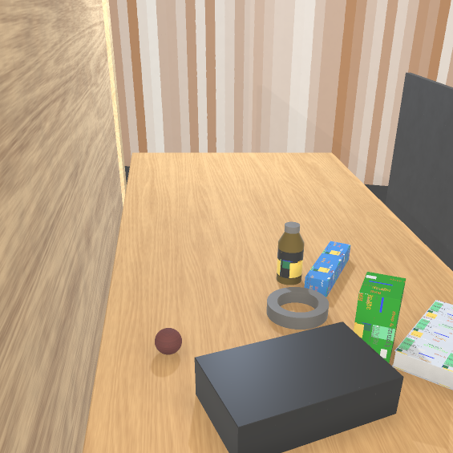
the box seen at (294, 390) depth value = 69.4 centimetres
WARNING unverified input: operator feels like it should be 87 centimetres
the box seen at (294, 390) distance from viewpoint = 69.4 centimetres
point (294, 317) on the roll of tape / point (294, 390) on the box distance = 25.6 centimetres
